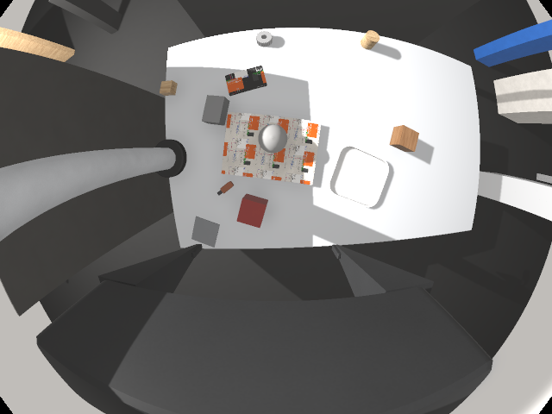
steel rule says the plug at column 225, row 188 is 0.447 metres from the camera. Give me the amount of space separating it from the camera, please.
0.447 metres
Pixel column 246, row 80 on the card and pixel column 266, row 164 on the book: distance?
roughly 0.196 metres
